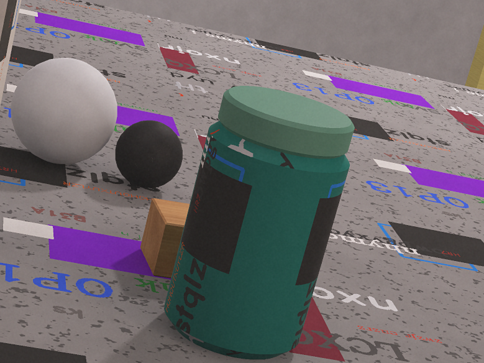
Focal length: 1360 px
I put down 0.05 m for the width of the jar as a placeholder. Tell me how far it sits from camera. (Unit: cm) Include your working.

True span ≈ 6.7 cm
Edges: (189, 204), (327, 243)
Span in pixels = √((327 − 189)² + (243 − 204)²) = 143 px
Depth = focal length × true span / span in pixels = 1360 × 6.7 / 143 = 63.7 cm
